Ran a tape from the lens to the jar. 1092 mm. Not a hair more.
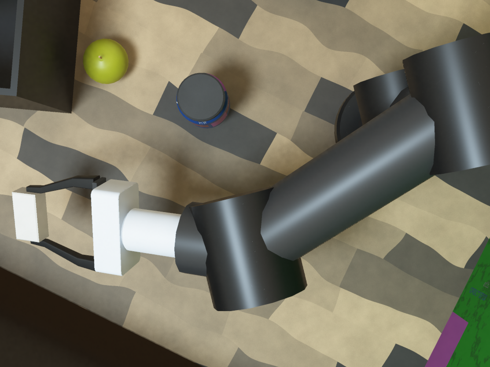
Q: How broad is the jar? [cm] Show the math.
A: Depth: about 109.2 cm (from the question)
Endpoints: (178, 108), (226, 92)
Apparent size = sqrt((226 - 178)^2 + (108 - 92)^2) = 51 px
Focal length: about 680 px
Real size = depth * apparent size / focal length = 109.2 * 51 / 680 = 8.2 cm
